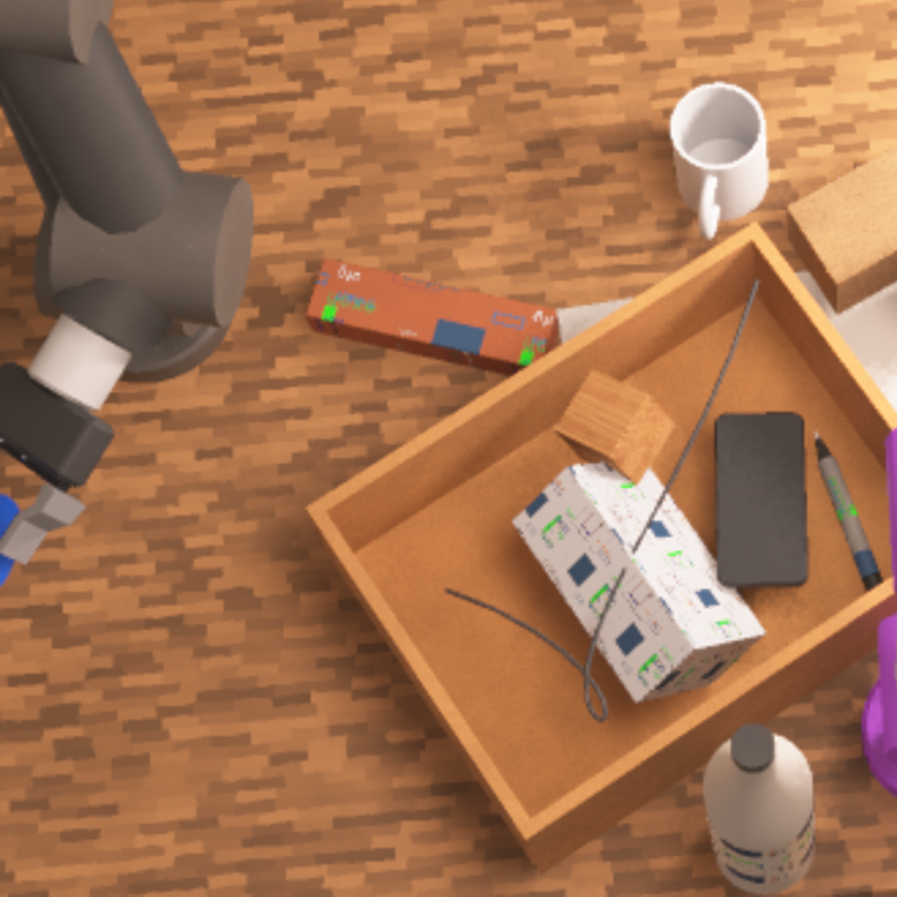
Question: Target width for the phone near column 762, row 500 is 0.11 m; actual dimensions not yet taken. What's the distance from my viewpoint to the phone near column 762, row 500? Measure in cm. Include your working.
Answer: True size ≈ 6.6 cm
Edge pixels: (718, 501), (805, 498)
Size in the image = sqrt((805 - 718)^2 + (501 - 498)^2) = 87 px
Focal length ≈ 3460 px
Distance = focal length * true size / size in the image = 3460 * 6.6 / 87 = 262.5 cm
